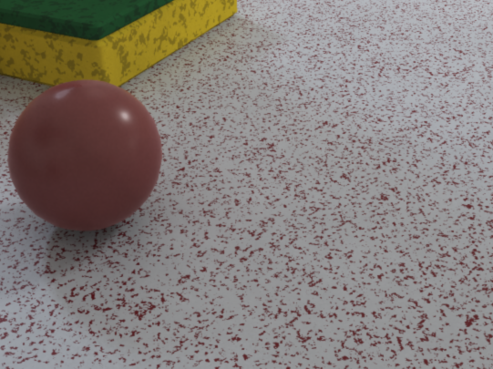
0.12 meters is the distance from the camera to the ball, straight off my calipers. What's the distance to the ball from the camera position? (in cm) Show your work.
Distance from the camera = 12.0 cm (given)
So the depth is 12.0 cm.
